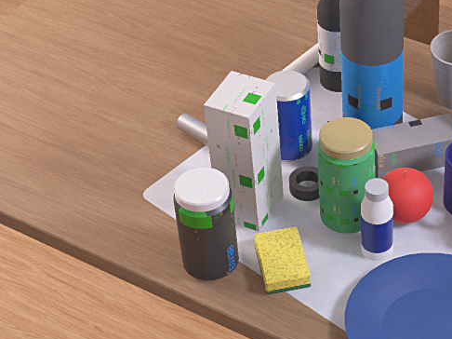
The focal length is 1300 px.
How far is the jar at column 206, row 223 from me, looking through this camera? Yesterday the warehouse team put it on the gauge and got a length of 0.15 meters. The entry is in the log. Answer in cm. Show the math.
Real span: about 15.0 cm (as stated)
Endpoints: (199, 167), (211, 279)
Span in the image = sqrt((211 - 199)^2 + (279 - 167)^2) = 113 px
Distance = focal length * real span / span in the image = 1300 * 15.0 / 113 = 172.6 cm
